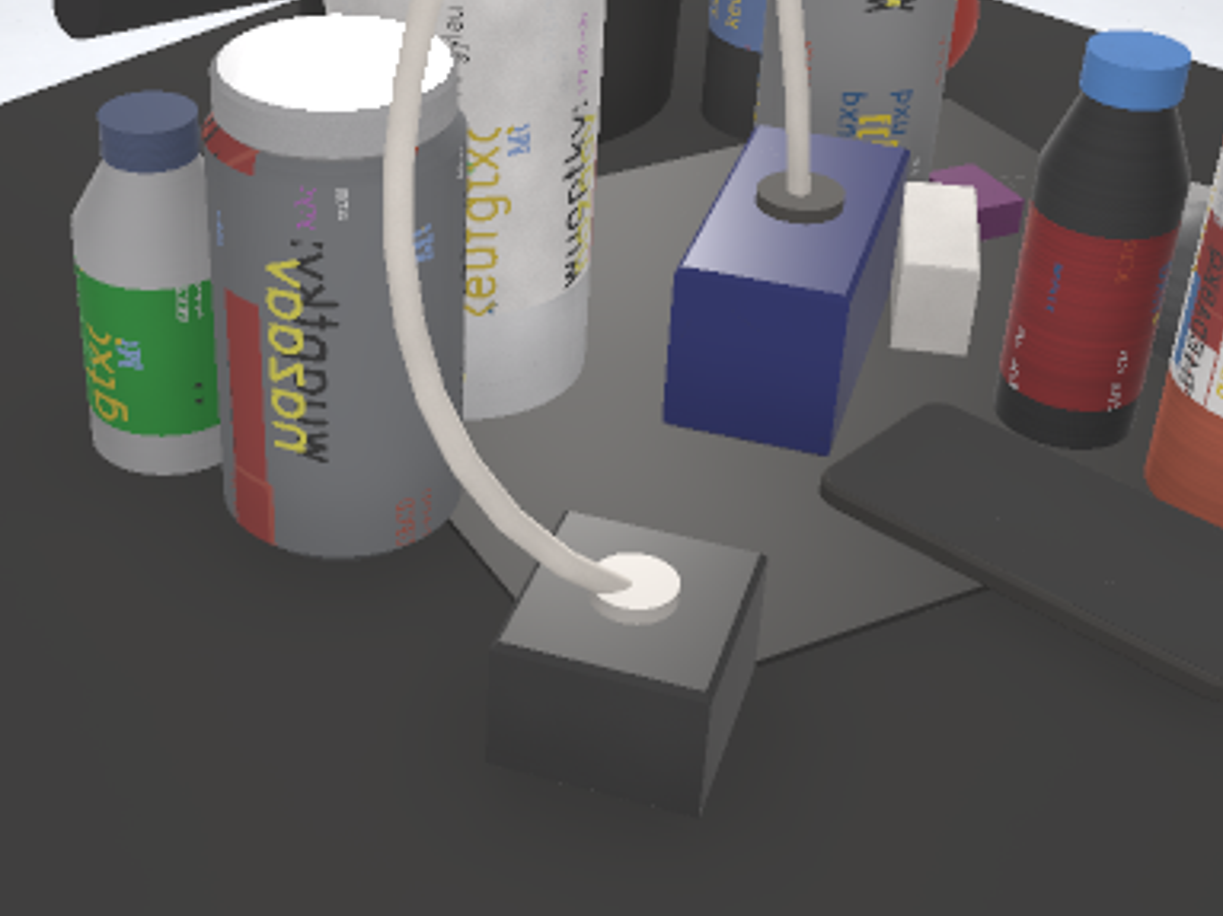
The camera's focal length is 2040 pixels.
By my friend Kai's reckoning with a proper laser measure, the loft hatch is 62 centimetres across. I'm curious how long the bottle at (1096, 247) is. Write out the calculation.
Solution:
Distance from the camera ≈ 63.5 cm
Edge pixels: (1060, 444), (1142, 34)
Span in the image = √((1142 - 1060)² + (444 - 34)²) = 418 px
True span = distance from the camera × span in the image / focal length = 63.5 × 418 / 2040 = 13.0 cm
